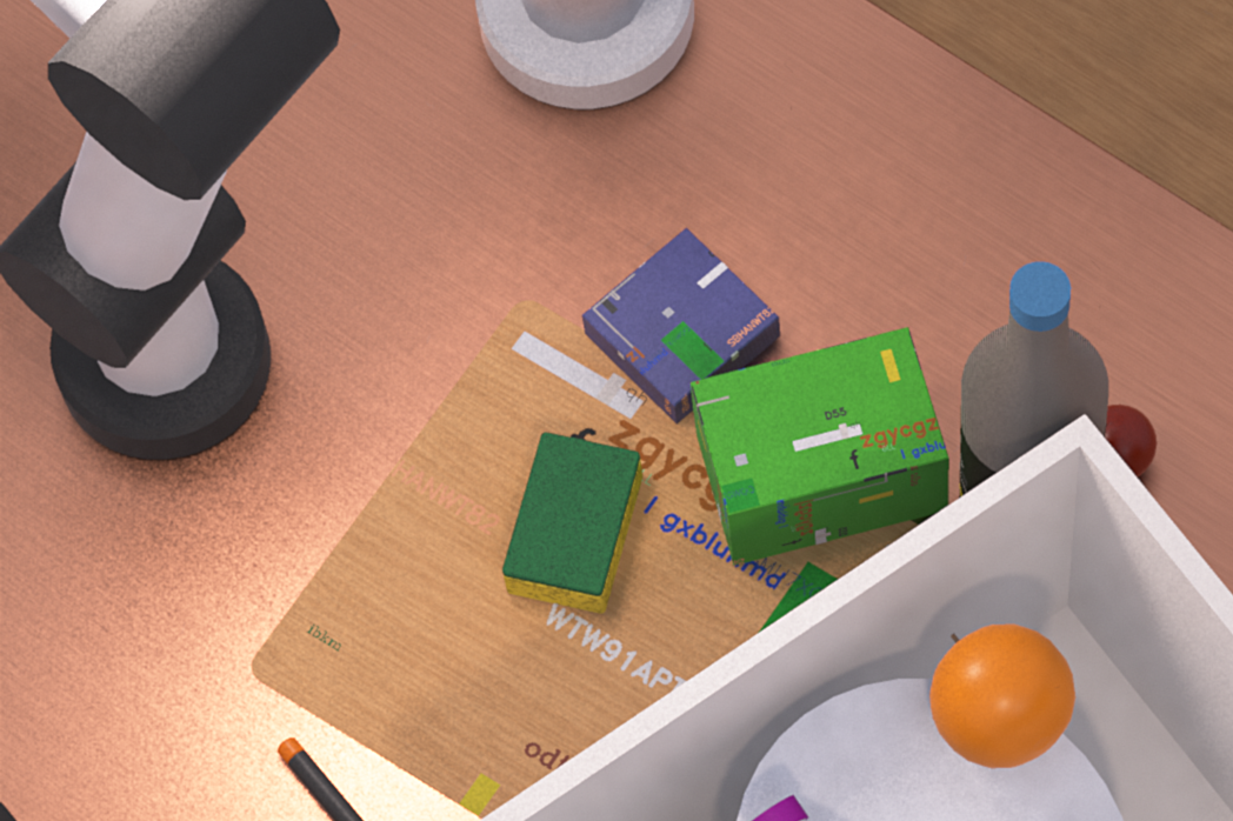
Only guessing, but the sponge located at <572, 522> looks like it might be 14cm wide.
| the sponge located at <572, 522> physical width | 6cm |
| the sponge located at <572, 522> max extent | 9cm |
